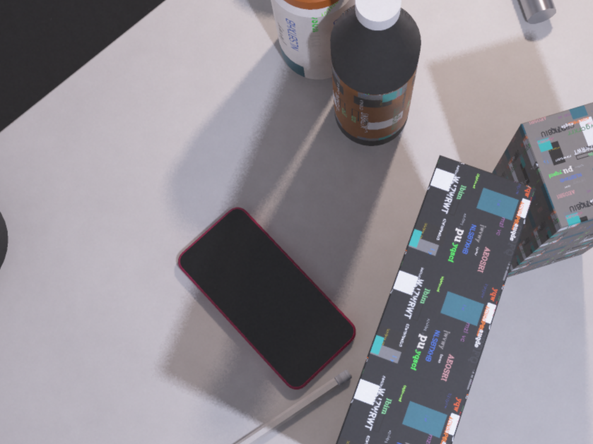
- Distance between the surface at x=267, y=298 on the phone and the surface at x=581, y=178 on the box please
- Approximately 29.4 centimeters.
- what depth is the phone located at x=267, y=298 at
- Approximately 69.5 centimeters.
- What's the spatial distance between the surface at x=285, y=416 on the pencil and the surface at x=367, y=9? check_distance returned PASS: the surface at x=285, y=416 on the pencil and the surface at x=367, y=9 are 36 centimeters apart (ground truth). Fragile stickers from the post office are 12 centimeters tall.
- 36 centimeters.
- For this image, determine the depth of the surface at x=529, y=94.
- Approximately 78.9 centimeters.
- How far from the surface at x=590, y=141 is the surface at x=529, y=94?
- Approximately 25.3 centimeters.
